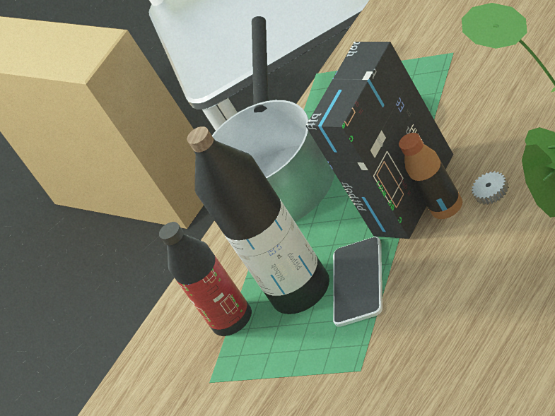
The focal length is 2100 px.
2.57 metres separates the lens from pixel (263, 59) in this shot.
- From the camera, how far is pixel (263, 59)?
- 2.57 metres
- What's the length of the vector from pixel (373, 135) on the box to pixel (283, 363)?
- 0.27 metres
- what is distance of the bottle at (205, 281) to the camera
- 2.33 metres
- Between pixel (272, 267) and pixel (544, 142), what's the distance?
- 0.34 metres
